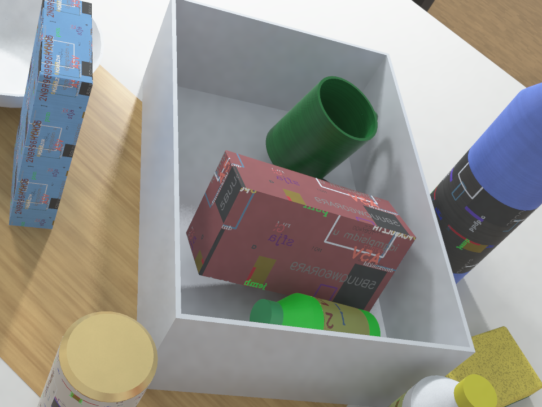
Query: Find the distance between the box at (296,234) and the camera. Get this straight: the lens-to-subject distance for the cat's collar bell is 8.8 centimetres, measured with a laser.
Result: 64 centimetres
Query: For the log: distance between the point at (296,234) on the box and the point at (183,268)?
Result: 12.4 centimetres
